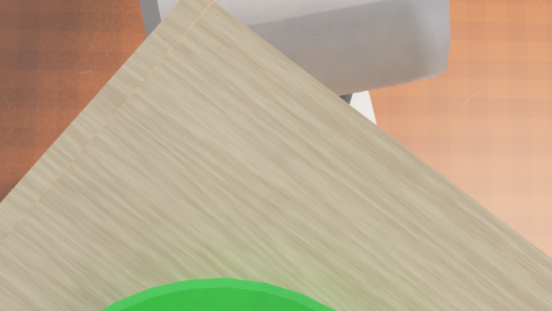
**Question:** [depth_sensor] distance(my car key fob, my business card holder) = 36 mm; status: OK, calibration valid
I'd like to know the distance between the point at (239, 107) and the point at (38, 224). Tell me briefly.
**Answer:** Estimated: 76 mm.

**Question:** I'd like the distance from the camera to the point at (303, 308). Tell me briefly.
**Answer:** About 641 mm from the camera.

